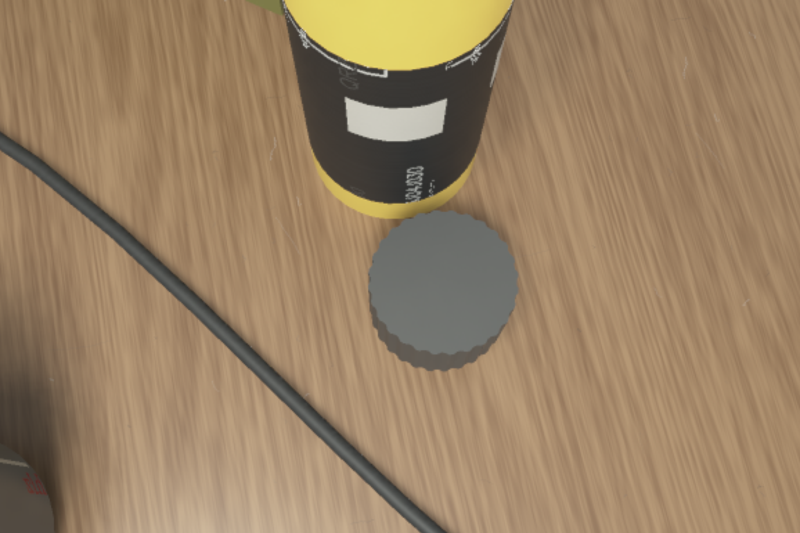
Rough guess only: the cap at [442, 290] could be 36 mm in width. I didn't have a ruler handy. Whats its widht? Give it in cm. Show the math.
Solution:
Distance from the camera: about 27.0 cm
Edge pixels: (368, 290), (518, 290)
Size in pixels = 518 - 368 = 150 px
Focal length: about 820 px
True size = distance from the camera * size in pixels / focal length = 27.0 * 150 / 820 = 4.9 cm
